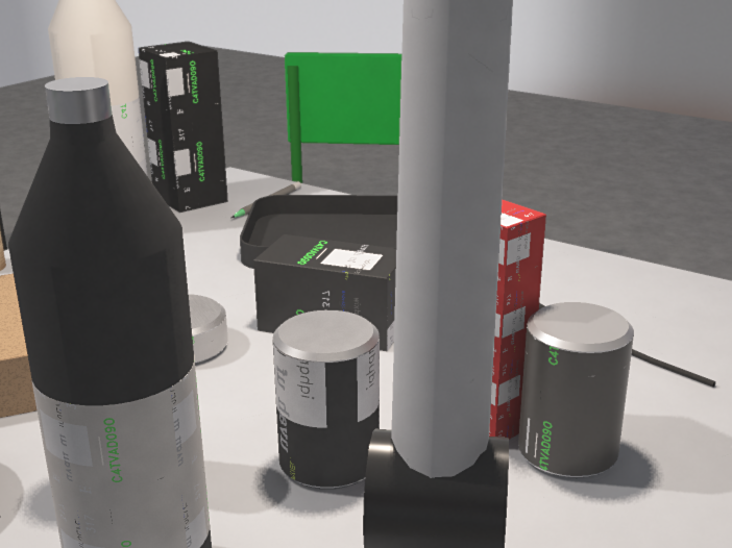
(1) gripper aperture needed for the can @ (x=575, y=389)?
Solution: About 2.8 inches.
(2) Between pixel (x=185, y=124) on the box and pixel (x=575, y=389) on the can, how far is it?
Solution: About 26.7 inches.
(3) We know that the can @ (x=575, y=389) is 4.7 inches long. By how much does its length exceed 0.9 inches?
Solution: 3.8 inches.
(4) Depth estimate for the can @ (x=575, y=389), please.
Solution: About 25.1 inches.
